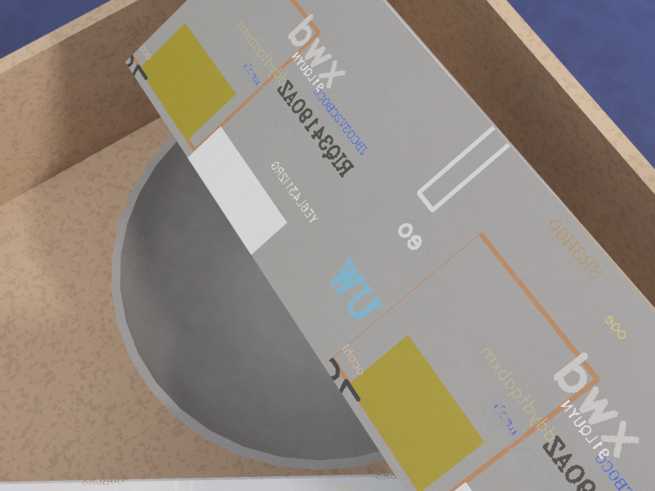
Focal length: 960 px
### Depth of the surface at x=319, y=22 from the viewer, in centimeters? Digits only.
25.6

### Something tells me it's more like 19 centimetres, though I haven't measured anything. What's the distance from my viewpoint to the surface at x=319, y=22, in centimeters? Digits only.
25.6

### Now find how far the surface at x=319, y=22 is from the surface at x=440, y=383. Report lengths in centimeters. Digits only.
10.2

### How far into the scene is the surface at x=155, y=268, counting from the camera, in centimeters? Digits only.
34.8

